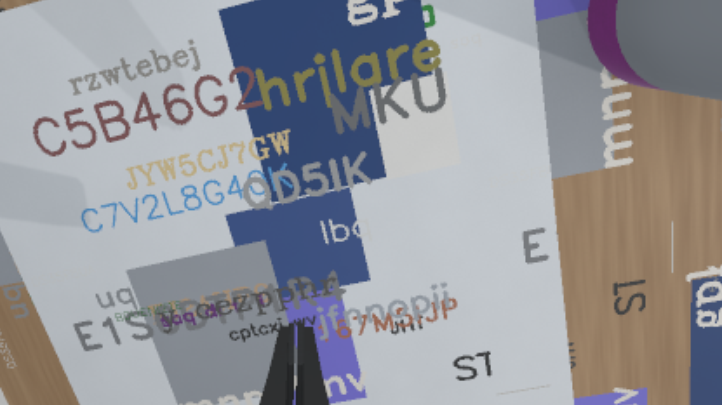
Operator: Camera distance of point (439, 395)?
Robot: 21.4 cm
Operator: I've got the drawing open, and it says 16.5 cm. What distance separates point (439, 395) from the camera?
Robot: 16.5 cm
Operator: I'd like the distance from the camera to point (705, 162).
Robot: 14.5 cm
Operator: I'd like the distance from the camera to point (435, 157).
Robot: 13.6 cm
